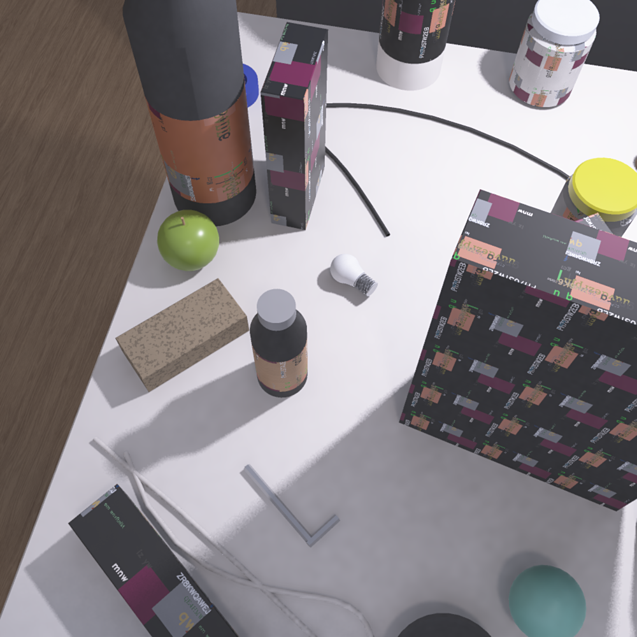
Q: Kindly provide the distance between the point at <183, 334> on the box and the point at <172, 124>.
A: The Euclidean distance from the point at <183, 334> on the box to the point at <172, 124> measures 184mm.
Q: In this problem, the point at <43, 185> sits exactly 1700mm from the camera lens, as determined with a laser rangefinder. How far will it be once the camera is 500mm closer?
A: Going by the figure you gave, it's 1200mm.
